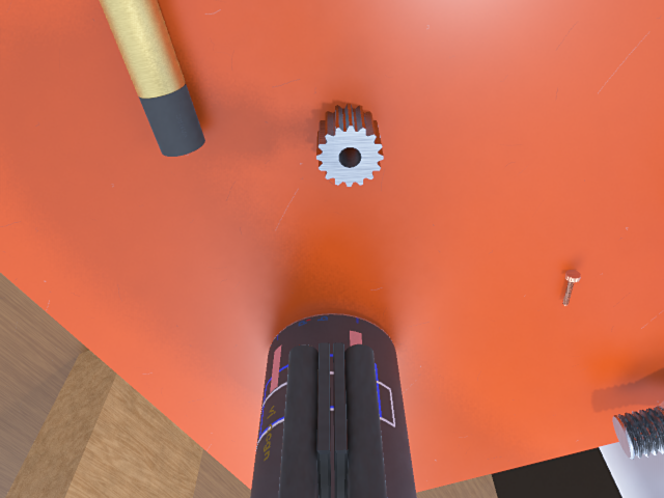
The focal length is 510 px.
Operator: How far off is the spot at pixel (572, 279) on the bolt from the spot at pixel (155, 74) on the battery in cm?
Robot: 21.2 cm
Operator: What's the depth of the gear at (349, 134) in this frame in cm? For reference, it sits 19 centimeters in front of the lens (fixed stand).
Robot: 19 cm
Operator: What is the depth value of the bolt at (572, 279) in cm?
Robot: 25.5 cm
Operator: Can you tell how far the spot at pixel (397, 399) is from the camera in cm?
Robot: 24.9 cm
